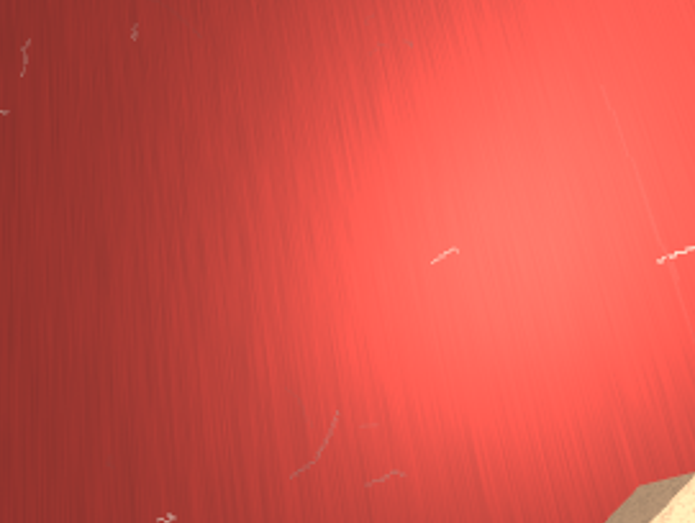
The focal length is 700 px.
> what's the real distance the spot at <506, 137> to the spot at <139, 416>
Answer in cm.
Straight-line distance, the spot at <506, 137> to the spot at <139, 416>: 11.6 cm.
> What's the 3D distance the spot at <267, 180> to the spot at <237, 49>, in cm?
The spot at <267, 180> and the spot at <237, 49> are 4.3 cm apart.
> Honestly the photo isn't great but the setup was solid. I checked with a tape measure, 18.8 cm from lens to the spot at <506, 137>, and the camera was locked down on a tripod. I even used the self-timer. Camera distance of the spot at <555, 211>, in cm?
The spot at <555, 211> sits 18 cm from the camera.
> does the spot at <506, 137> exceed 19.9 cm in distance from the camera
nope
